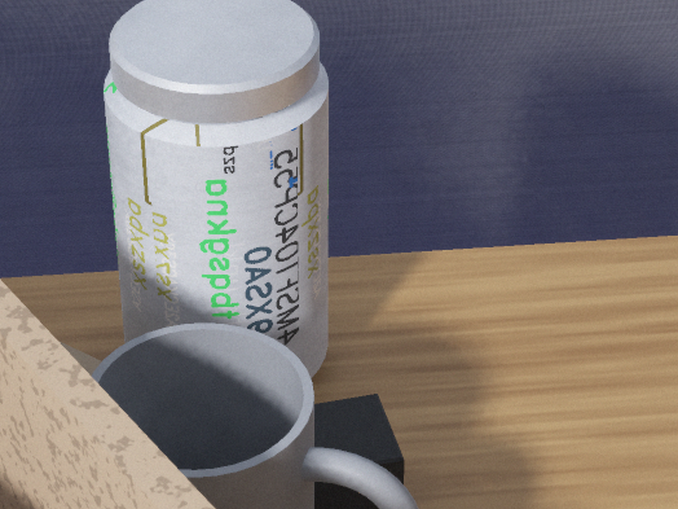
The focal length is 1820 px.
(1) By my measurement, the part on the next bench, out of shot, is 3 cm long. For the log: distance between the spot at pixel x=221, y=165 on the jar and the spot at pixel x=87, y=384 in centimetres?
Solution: It's about 12 cm.
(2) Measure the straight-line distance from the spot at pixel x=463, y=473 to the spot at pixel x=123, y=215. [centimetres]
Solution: Roughly 15 cm in a straight line.
